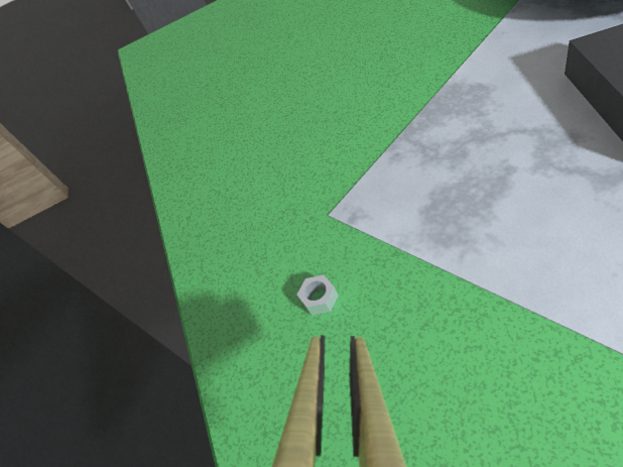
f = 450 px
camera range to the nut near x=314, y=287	21.9 centimeters
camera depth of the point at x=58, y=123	208.9 centimeters
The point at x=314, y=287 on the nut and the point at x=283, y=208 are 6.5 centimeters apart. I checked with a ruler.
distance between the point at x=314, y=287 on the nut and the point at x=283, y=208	6.5 centimeters
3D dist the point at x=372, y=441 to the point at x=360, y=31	34.5 centimeters
